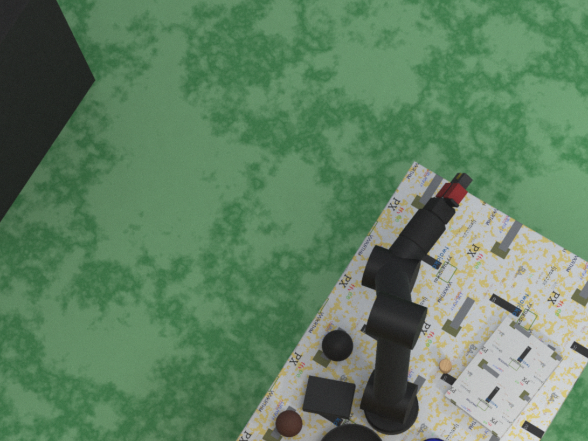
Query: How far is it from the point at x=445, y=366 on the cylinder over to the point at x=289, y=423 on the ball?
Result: 0.35 m
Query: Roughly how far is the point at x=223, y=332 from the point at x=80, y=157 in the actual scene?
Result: 0.57 m
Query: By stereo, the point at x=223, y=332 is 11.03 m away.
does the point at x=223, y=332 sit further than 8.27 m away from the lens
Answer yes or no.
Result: Yes
